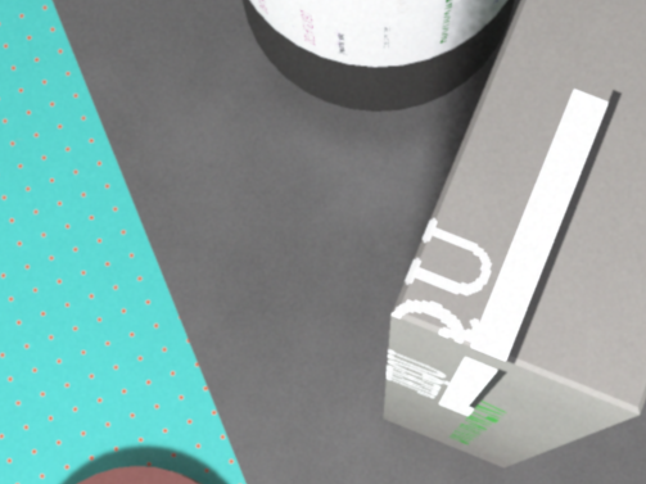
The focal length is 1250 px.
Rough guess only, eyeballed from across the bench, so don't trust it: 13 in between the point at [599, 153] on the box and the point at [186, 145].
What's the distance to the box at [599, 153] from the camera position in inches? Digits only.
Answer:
7.4
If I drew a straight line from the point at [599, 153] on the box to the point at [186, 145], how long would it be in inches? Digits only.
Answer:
8.9
